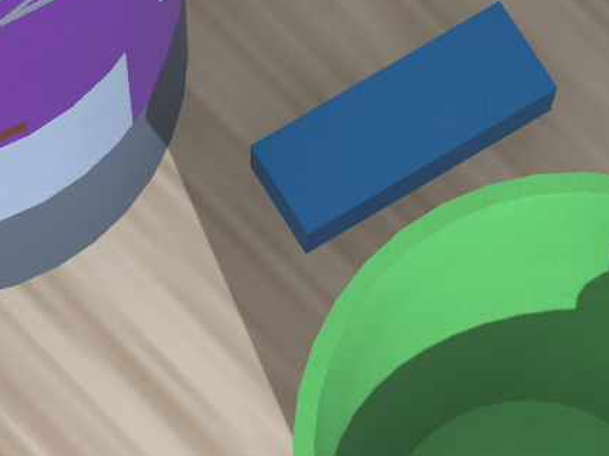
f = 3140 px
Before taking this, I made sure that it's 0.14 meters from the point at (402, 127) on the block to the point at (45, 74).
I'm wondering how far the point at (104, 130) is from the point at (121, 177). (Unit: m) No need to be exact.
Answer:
0.04 meters.
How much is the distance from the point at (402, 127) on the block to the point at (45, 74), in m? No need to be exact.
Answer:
0.14 meters.
